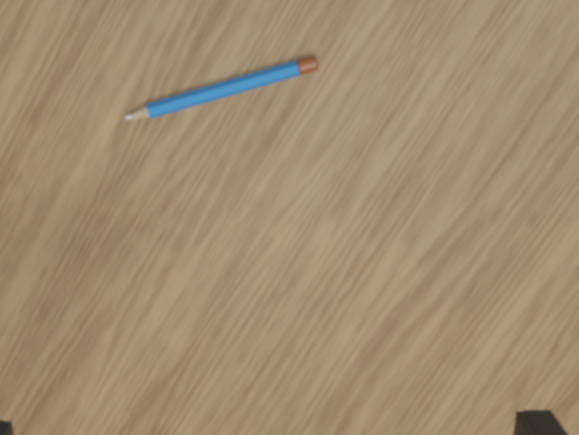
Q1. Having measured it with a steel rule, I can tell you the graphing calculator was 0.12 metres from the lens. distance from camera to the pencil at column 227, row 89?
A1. 0.41 metres

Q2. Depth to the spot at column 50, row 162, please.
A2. 0.42 metres

